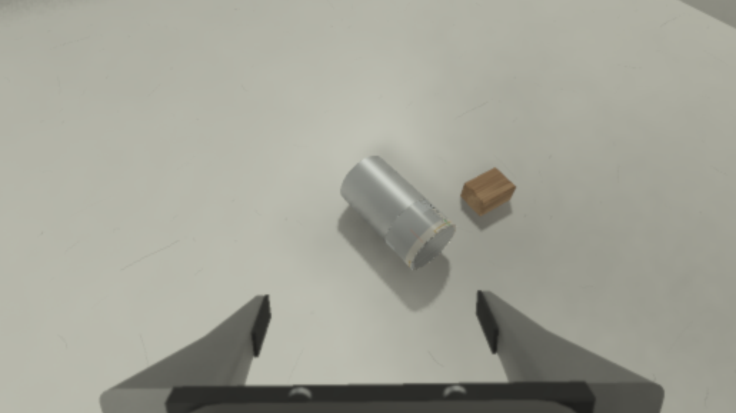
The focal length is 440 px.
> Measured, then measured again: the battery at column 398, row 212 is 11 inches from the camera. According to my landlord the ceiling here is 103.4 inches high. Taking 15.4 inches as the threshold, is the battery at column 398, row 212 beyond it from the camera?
Nope.
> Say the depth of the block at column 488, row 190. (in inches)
12.6 inches.
